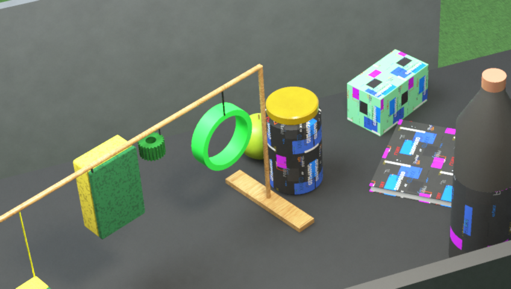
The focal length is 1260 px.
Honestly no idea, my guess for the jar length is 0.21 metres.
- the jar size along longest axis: 0.16 metres
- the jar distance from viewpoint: 1.82 metres
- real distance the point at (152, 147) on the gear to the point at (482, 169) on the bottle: 0.42 metres
